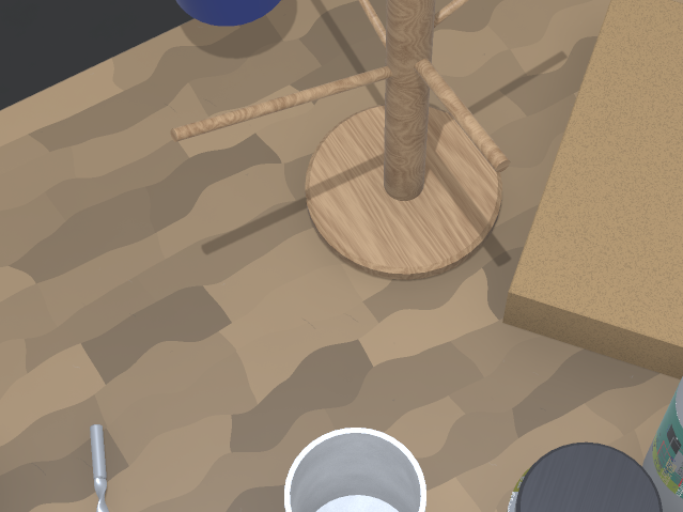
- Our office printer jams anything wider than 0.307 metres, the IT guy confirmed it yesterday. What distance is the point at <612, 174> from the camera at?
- 0.958 metres
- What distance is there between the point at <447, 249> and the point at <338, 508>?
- 0.178 metres
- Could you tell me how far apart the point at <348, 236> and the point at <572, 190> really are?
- 0.142 metres
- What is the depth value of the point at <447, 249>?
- 0.971 metres
